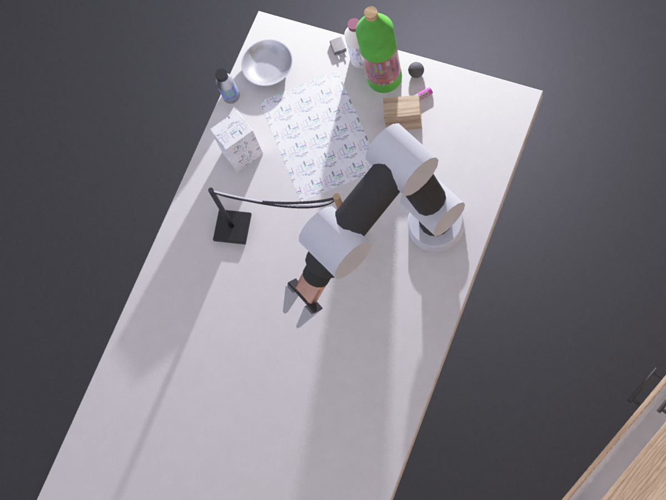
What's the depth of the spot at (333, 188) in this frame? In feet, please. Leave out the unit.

10.1

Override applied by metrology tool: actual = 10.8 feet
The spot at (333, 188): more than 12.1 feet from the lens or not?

No

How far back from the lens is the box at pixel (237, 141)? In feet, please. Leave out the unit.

10.6

